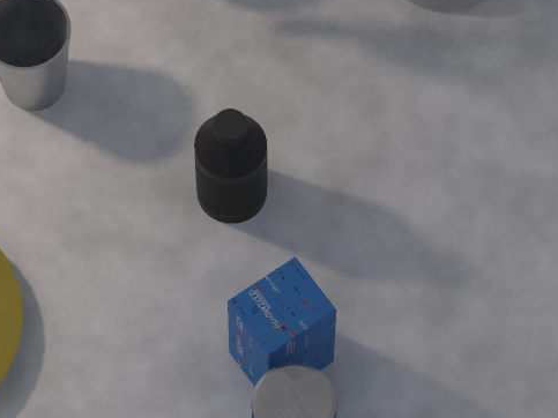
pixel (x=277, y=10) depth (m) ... 2.81
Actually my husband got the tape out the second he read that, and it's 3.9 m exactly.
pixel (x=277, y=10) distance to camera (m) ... 3.9
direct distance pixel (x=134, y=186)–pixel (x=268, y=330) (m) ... 0.37
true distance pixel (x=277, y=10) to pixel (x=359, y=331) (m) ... 0.47
